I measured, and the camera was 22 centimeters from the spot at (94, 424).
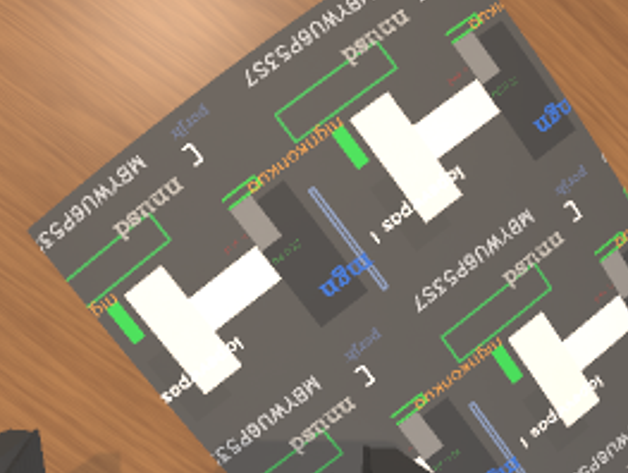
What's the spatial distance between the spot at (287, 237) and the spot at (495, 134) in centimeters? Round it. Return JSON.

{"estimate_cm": 6}

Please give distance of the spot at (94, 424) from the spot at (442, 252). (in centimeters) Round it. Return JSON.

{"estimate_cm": 11}

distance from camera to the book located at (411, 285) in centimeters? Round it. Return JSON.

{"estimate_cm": 21}

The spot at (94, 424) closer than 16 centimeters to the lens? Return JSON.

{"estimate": false}

